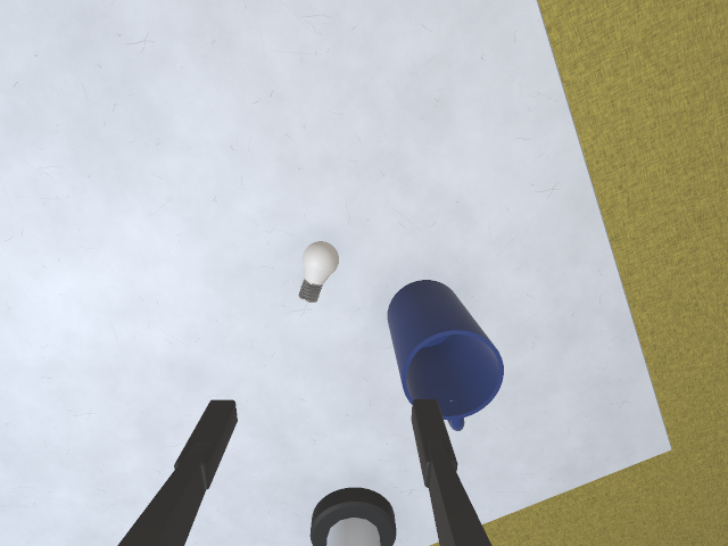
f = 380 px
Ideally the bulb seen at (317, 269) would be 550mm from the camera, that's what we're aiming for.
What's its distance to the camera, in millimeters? About 294mm
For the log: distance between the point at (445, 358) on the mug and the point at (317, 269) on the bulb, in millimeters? About 132mm
